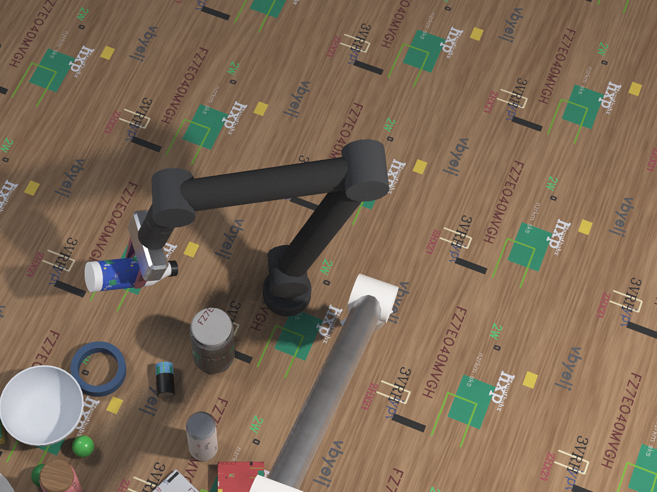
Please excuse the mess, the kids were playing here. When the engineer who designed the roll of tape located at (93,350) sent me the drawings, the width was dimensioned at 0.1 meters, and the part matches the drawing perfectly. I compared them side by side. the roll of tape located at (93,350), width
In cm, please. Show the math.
True size: about 10.0 cm, as given
Answer: 10.0 cm
